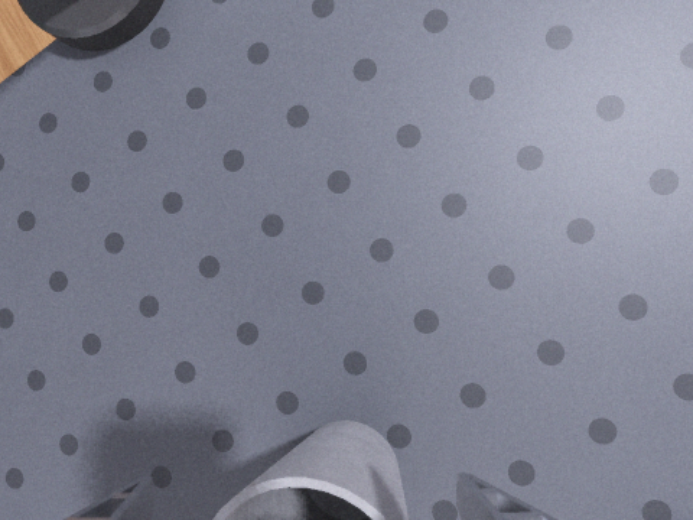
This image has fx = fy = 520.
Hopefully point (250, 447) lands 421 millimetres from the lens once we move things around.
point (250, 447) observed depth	272 millimetres
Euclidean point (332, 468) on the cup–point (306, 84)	190 millimetres
